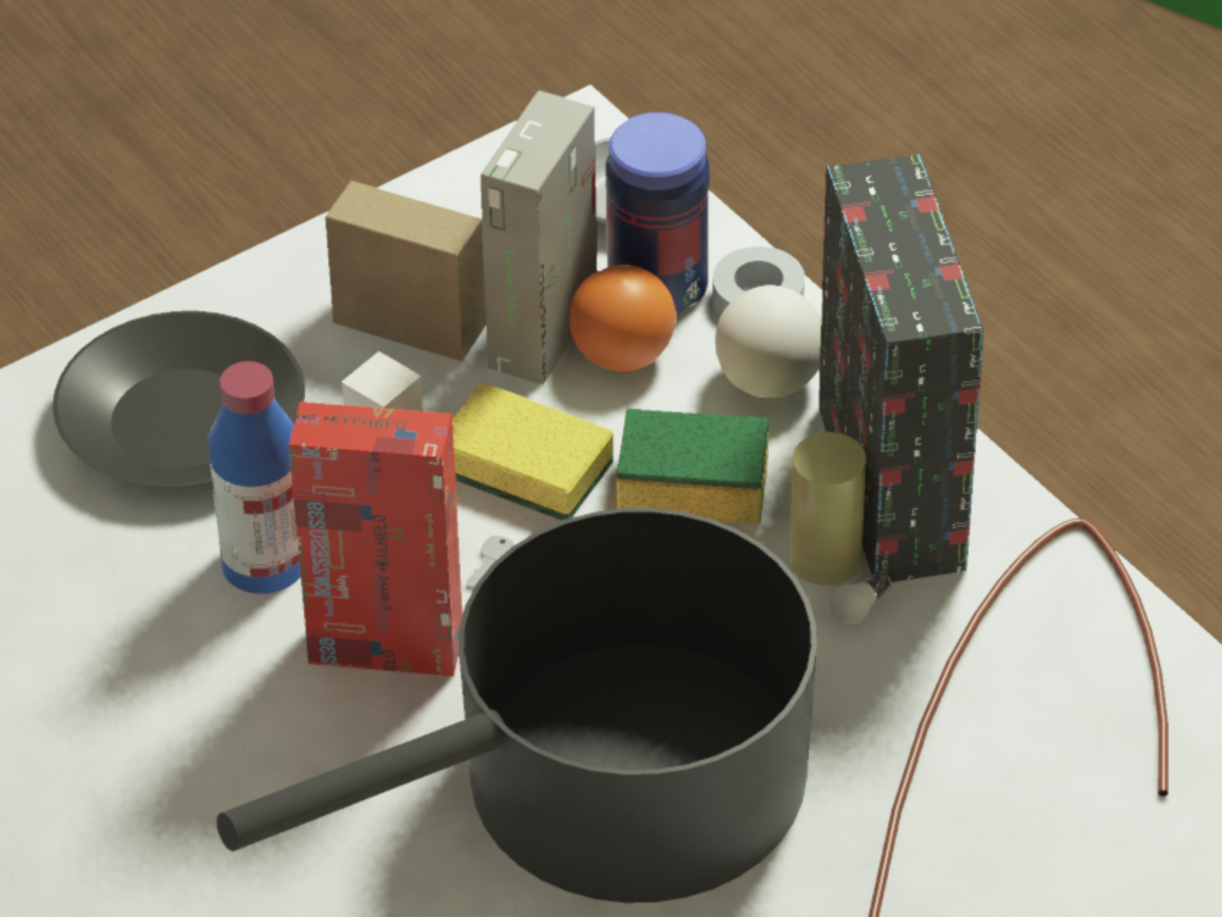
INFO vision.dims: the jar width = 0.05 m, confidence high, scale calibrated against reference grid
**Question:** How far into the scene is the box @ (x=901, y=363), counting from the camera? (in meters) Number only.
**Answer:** 1.92

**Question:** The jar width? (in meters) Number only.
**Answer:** 0.05

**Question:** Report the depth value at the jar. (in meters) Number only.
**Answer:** 2.09

